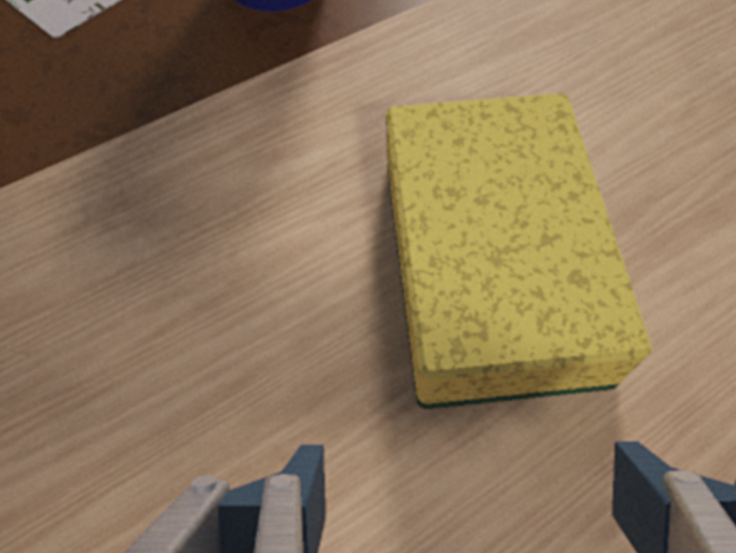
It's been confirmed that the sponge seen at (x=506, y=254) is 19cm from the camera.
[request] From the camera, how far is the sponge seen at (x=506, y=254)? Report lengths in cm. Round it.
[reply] 19cm
